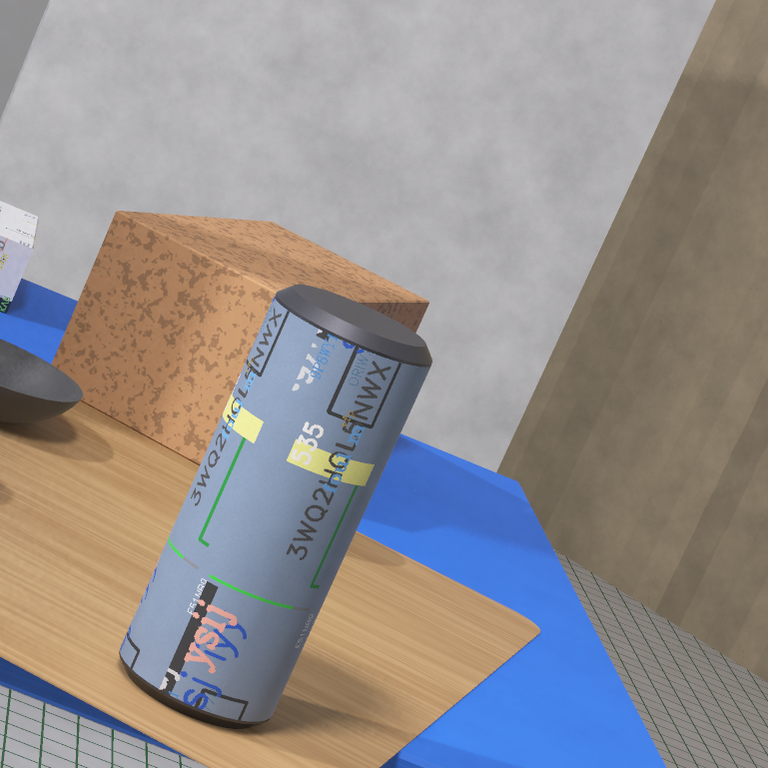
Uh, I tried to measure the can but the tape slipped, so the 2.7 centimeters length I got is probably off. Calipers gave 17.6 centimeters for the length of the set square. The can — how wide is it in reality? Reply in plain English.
The can has a width of 5.2 centimeters.
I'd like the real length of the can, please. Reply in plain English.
Along its longest axis, the can measures 13.8 centimeters.
